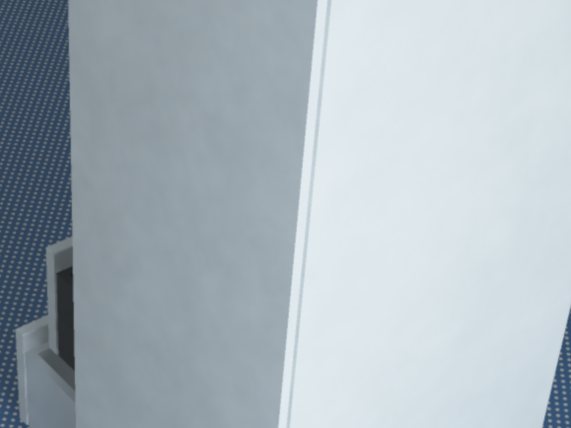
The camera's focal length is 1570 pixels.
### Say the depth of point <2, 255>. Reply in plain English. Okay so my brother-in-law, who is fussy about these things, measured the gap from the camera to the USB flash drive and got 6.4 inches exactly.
Seen from the camera, point <2, 255> lies at a depth of 67.6 inches.

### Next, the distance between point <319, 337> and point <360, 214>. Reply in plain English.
Measured point to point, point <319, 337> and point <360, 214> are 3.8 inches apart.

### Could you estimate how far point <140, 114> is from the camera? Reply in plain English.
Measured from the camera, point <140, 114> is 42.2 inches away.

